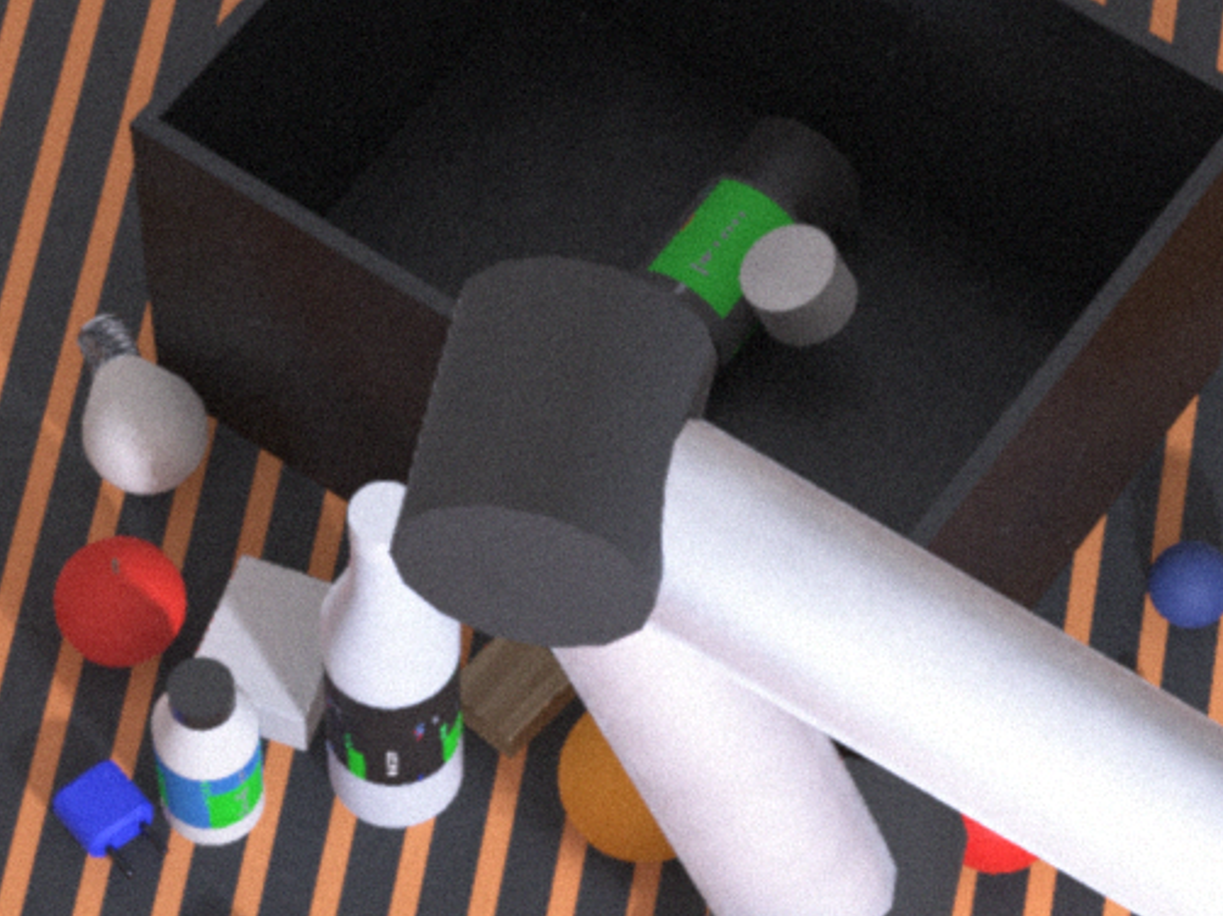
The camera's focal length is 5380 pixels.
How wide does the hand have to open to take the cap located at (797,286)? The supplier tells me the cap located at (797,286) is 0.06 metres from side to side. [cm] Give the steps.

Actual size ≈ 6.0 cm, as given
Answer: 6.0 cm
